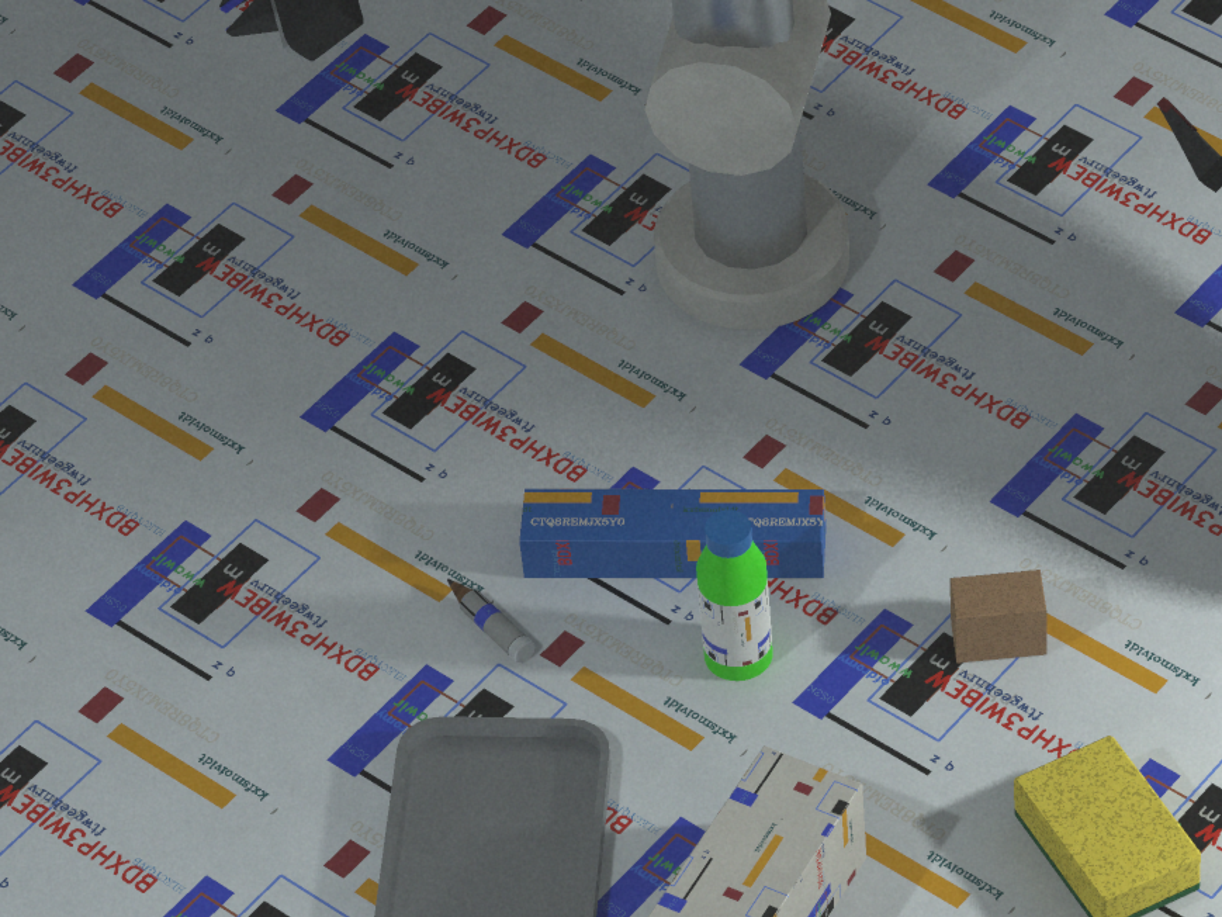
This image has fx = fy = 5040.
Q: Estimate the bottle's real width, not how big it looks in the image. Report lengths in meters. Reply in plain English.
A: The width across the bottle works out to 0.04m.
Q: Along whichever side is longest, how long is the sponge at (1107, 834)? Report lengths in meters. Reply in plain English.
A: The longest visible dimension of the sponge at (1107, 834) is 0.12m.
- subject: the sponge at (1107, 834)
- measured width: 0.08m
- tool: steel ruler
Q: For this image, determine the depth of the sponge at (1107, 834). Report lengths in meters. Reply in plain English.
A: The depth of the sponge at (1107, 834) is 3.17m.
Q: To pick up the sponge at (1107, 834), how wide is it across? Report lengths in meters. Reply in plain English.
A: The sponge at (1107, 834) has a width of 0.08m.
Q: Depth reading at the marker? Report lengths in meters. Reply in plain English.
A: The scene depth at the marker is 3.33m.
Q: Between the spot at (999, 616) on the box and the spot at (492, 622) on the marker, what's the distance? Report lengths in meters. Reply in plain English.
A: A straight line from the spot at (999, 616) on the box to the spot at (492, 622) on the marker would be 0.34m long.
